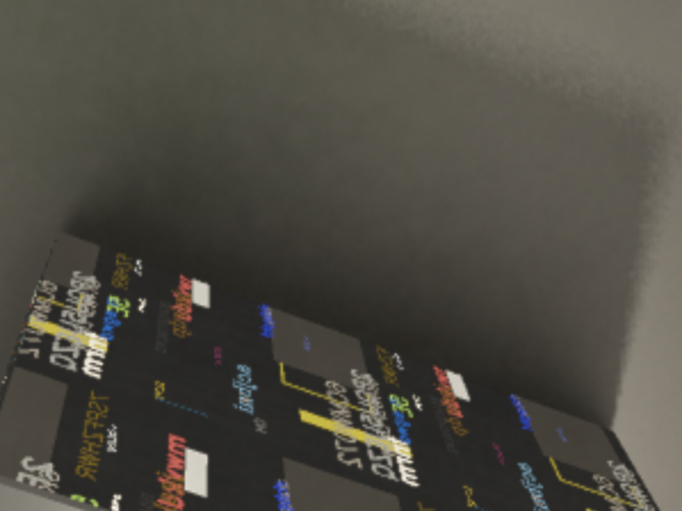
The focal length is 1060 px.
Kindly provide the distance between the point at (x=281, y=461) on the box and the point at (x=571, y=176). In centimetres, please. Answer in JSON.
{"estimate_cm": 9.2}

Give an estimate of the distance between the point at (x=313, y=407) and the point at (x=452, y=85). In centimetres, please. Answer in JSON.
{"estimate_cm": 7.1}

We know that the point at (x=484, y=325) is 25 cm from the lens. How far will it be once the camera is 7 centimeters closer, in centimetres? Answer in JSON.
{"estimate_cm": 18}

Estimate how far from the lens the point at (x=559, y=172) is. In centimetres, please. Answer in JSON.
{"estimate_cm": 23.5}

